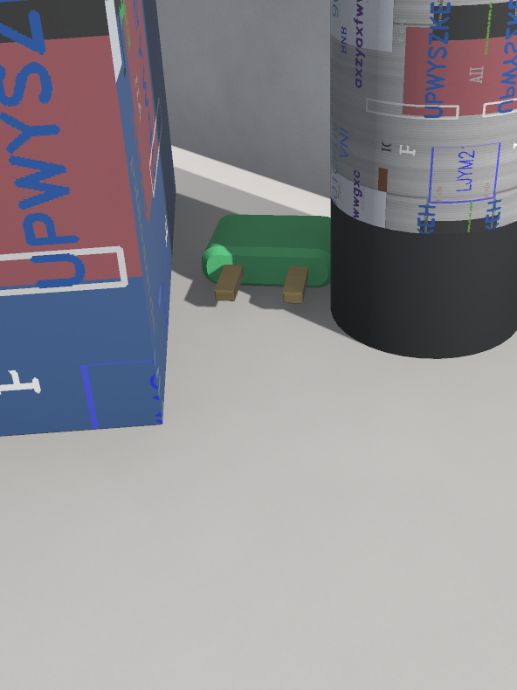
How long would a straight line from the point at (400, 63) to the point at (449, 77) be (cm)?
Approx. 1.2 centimeters
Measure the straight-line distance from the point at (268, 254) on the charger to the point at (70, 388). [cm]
Approx. 9.1 centimeters
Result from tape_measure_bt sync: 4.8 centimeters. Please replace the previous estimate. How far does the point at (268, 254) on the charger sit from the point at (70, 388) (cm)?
4.8 centimeters
